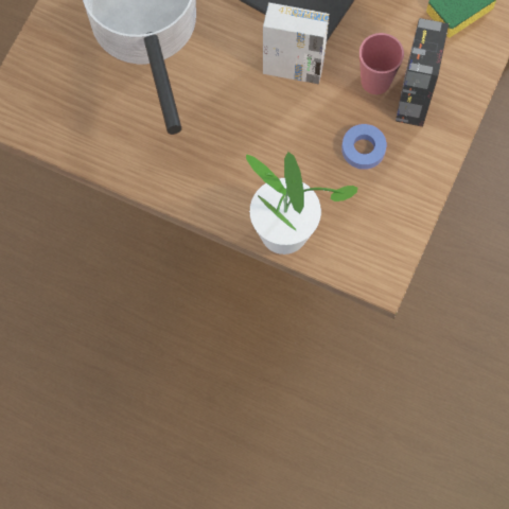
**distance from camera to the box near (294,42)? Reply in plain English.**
The z-distance from the camera to the box near (294,42) is 1.85 meters.

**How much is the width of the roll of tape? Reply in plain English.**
For the roll of tape, the width is 0.06 meters.

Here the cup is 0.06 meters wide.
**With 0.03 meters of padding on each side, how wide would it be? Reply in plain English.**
That would be 0.12 meters.

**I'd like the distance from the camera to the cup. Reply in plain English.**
The camera is separated from the cup by 1.91 meters.

